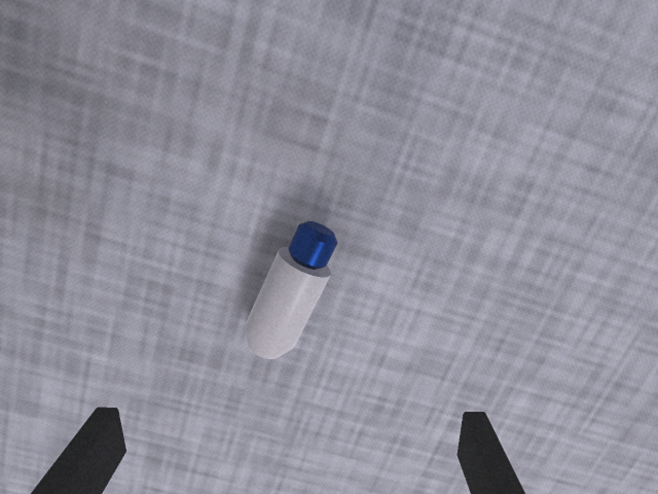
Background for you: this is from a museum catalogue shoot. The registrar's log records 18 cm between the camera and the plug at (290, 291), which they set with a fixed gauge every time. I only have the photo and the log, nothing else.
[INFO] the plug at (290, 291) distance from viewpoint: 18 cm.
